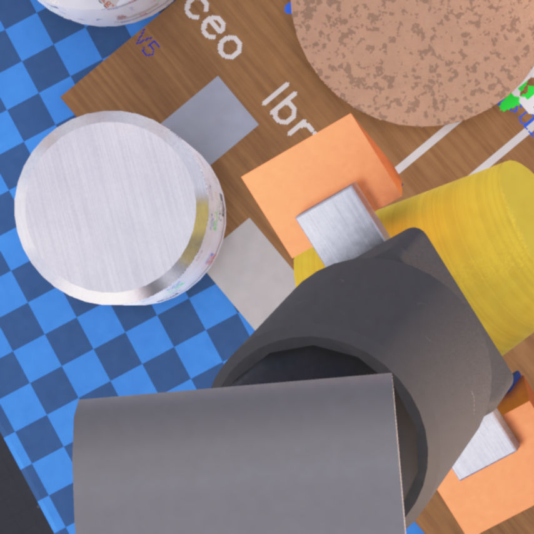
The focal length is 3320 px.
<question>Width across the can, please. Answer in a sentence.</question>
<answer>Width-wise, the can comes in at 6.6 cm.</answer>
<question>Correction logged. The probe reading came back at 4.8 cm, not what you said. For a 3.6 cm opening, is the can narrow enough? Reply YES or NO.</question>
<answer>NO</answer>
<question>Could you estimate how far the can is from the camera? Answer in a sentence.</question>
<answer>In camera coordinates, the can has a depth of 81.9 cm.</answer>
